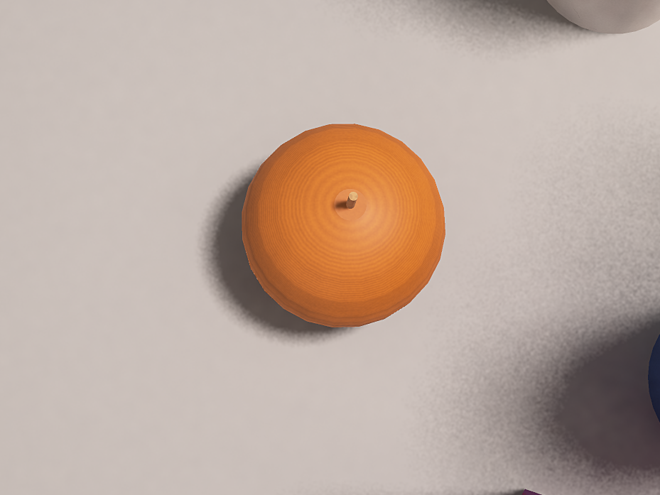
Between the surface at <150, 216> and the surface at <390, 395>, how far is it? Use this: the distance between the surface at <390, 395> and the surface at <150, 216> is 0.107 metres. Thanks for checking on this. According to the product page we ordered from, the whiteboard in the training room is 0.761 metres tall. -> 0.107 metres
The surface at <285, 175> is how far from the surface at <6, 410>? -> 0.13 metres
